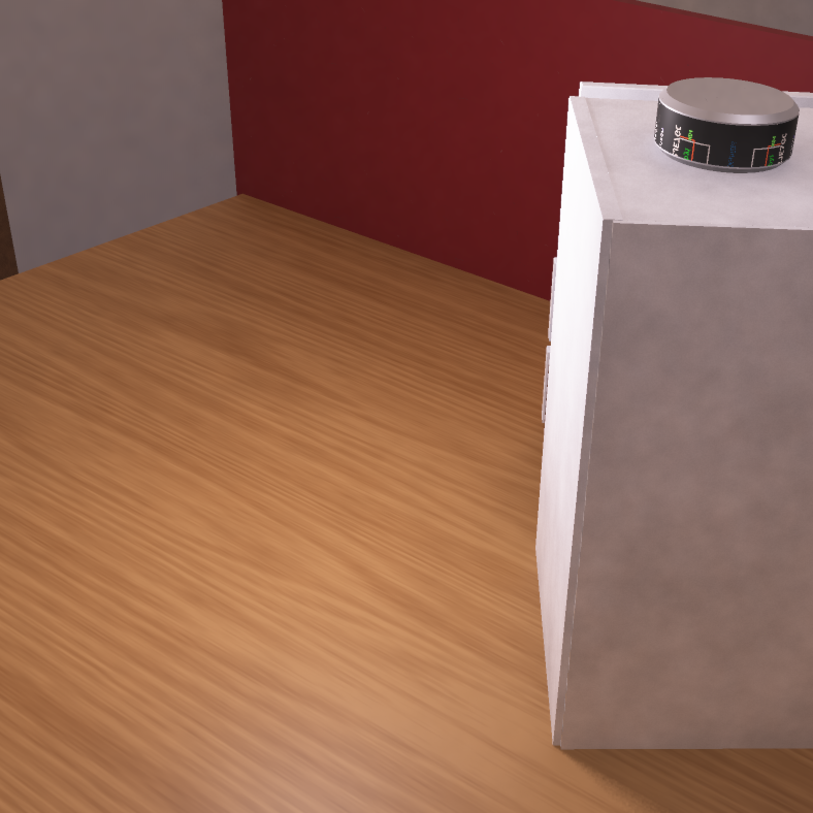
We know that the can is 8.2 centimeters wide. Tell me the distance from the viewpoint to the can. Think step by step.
Physical size = 8.2 cm (as stated)
Endpoints: (656, 116), (794, 134)
Size in the image = √((794 − 656)² + (134 − 116)²) = 139 px
Focal length ≈ 1170 px
Distance from the camera = focal length × physical size ÷ size in the image = 1170 × 8.2 ÷ 139 = 69.0 cm
